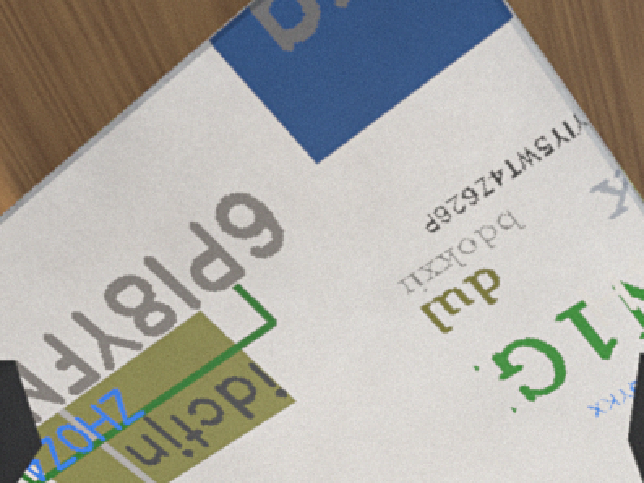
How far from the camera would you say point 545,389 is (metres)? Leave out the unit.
0.117
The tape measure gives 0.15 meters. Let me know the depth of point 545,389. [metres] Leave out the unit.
0.15
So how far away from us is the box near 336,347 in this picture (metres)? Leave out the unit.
0.151
